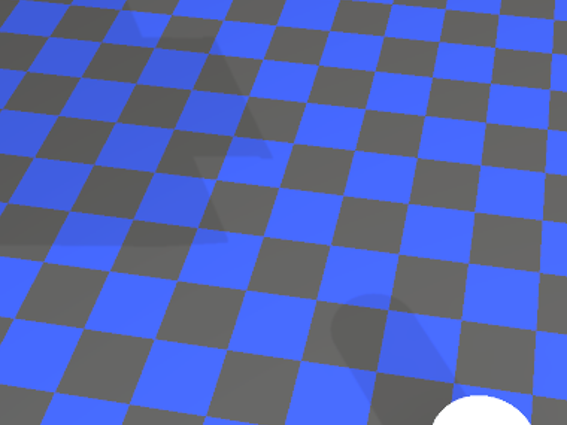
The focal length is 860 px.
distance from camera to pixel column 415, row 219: 22.8 cm
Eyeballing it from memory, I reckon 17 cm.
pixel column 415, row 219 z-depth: 22.8 cm
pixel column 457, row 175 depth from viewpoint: 23.8 cm
